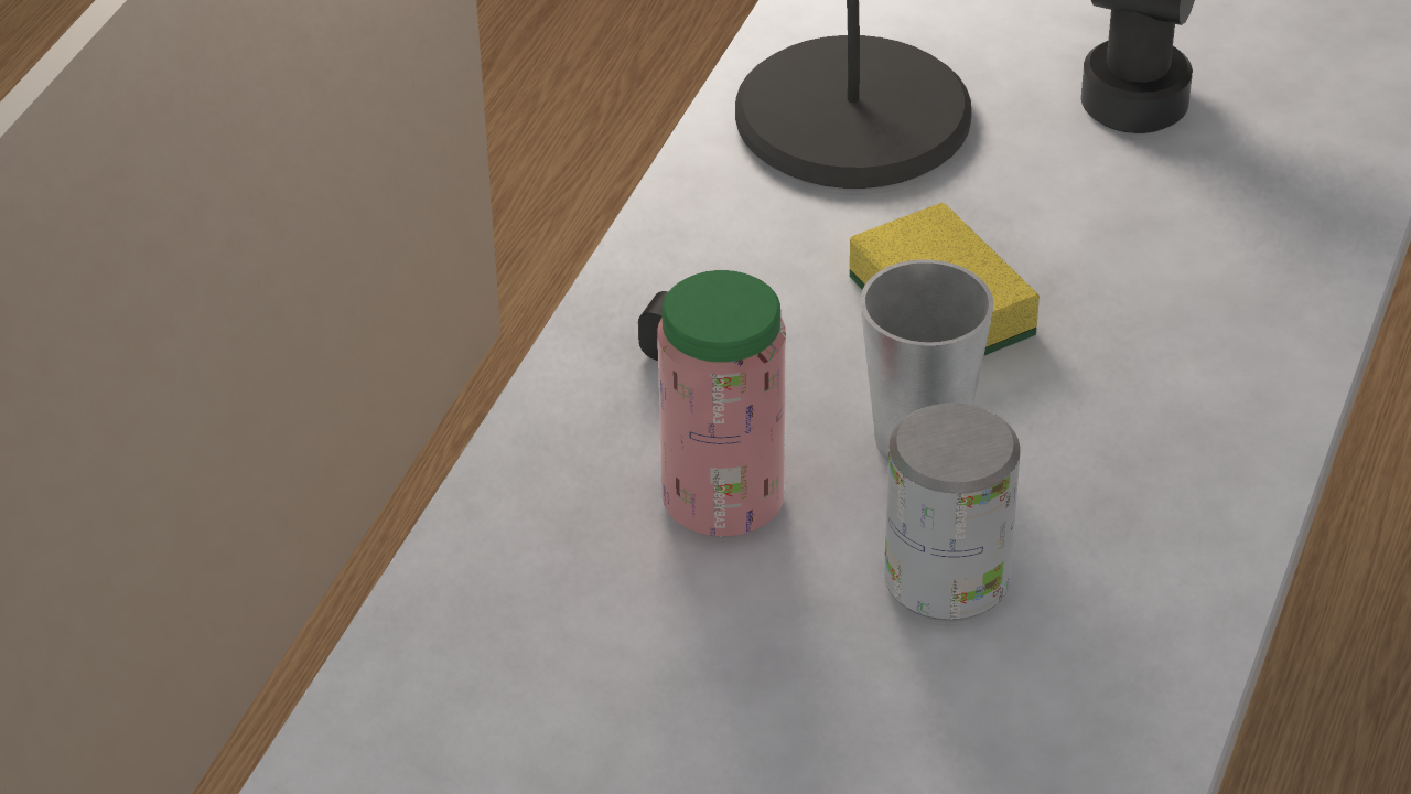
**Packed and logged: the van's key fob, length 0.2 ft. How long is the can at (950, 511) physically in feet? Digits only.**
0.4

